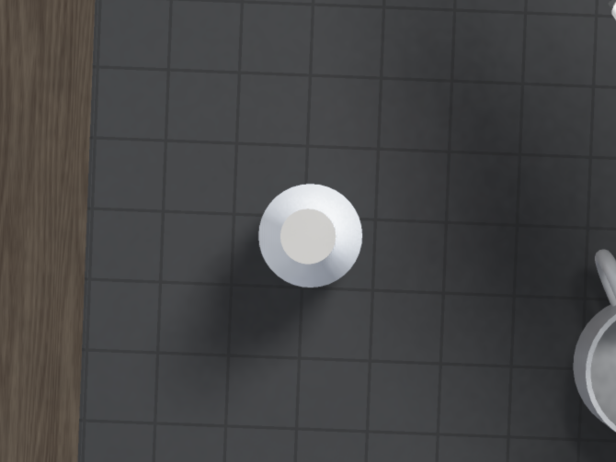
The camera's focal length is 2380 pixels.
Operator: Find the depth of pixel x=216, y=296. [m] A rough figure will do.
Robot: 1.5 m
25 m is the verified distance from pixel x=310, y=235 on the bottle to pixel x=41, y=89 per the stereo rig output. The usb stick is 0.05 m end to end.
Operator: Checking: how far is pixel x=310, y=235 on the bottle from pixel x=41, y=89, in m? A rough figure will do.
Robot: That 25 m doesn't fit this picture. I'd estimate 1.1 m.
